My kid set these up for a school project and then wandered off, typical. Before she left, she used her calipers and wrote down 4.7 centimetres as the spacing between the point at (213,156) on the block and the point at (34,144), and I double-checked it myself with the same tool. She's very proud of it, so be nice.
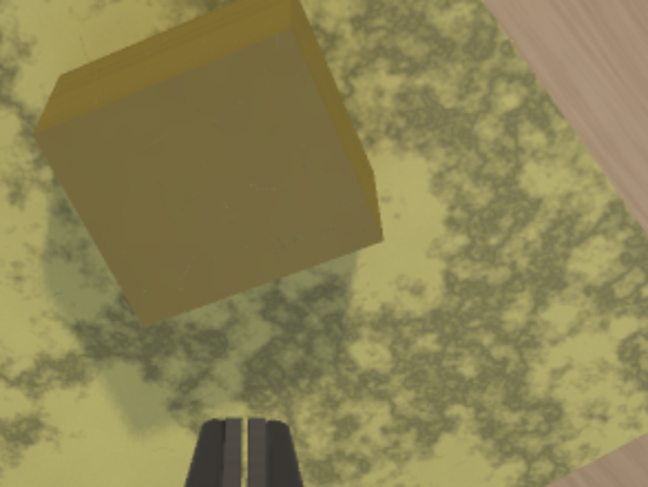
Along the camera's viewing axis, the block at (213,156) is 19.7 centimetres out.
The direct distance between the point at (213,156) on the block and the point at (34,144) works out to 4.7 centimetres.
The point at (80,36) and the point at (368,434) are 10.9 centimetres apart.
